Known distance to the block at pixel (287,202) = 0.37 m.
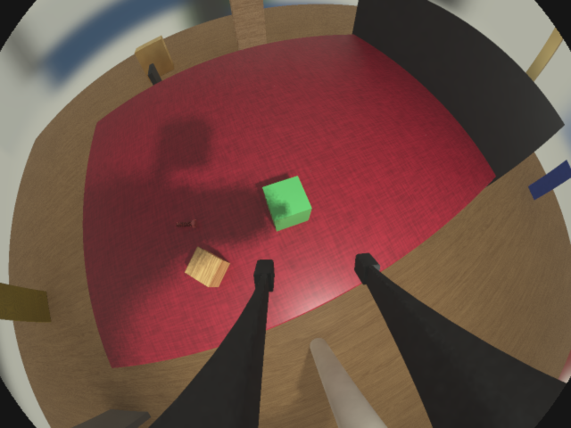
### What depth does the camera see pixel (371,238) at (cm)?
41.6

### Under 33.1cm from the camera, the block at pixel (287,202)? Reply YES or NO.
NO.

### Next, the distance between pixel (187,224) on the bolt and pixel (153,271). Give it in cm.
14.7

